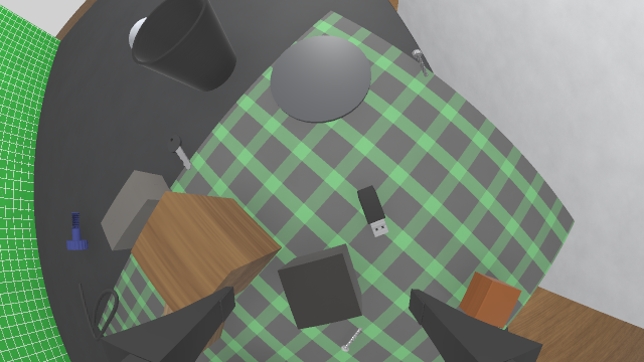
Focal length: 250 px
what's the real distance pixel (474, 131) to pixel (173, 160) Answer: 30.8 cm or so.
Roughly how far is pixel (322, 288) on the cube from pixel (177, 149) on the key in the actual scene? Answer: About 20.5 cm, straight-line.
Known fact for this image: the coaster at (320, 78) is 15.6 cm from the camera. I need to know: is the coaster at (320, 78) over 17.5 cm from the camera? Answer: no
